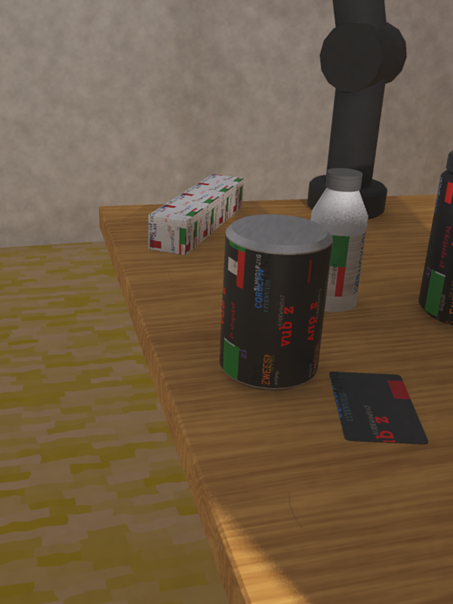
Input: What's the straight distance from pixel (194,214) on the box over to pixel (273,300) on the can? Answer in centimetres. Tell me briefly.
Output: approx 29.6 cm
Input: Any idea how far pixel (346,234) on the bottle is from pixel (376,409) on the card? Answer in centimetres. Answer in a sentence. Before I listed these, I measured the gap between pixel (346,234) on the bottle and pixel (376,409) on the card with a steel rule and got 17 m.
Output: It looks closer to 17.2 cm, so I'd double-check that 17 m.
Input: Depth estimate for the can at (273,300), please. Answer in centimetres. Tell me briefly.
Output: About 45.4 cm from the camera.
